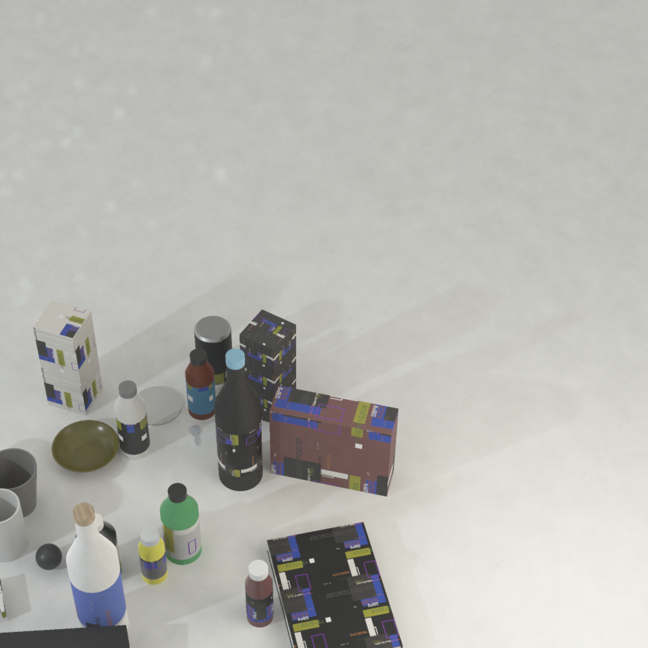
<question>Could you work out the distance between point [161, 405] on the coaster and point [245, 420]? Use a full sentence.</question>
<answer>A string stretched from point [161, 405] on the coaster to point [245, 420] would measure 30 cm.</answer>
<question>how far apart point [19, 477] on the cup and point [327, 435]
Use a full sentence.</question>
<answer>The segment joining point [19, 477] on the cup and point [327, 435] has a length of 53 cm.</answer>
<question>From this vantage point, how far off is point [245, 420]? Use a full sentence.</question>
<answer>The depth of point [245, 420] is 228 cm.</answer>
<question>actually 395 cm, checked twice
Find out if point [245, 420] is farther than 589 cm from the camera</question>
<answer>no</answer>
